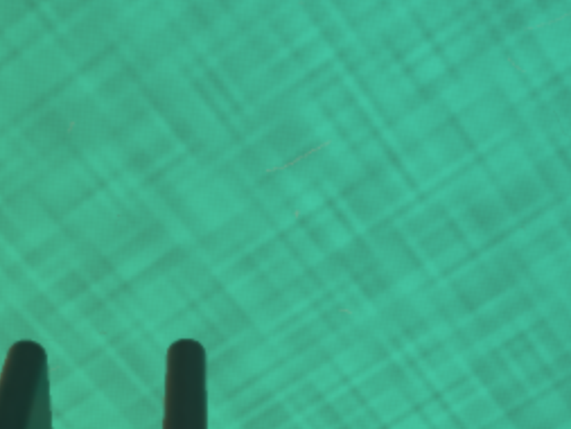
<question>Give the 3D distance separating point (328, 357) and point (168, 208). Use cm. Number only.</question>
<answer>6.8</answer>
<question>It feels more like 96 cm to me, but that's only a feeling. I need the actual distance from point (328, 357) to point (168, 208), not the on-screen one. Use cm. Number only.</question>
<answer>6.8</answer>
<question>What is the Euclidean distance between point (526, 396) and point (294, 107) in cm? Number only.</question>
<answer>11.9</answer>
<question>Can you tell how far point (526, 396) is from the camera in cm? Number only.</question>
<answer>30.1</answer>
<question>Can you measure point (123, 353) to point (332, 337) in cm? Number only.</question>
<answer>6.3</answer>
